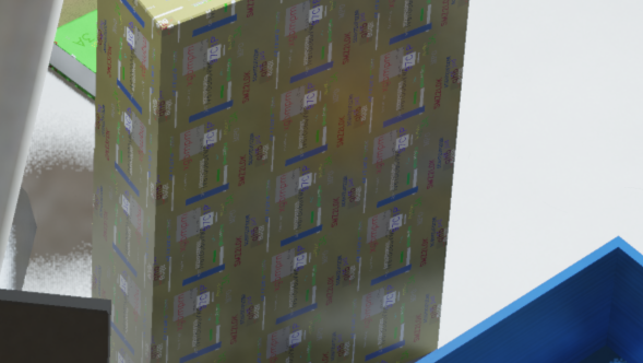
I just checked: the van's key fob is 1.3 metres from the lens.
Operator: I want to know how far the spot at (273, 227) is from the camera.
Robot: around 2.48 metres
